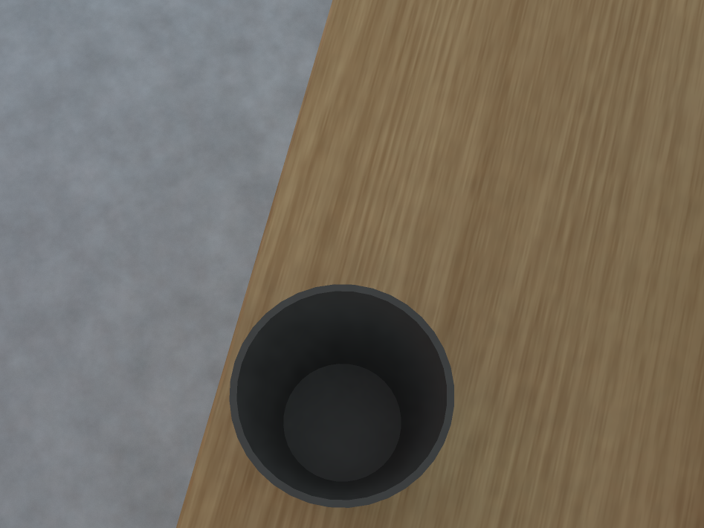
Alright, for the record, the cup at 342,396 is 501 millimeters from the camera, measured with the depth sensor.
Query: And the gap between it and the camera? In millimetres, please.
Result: 501 millimeters
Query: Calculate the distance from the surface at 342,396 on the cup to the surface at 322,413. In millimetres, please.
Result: 13 millimeters
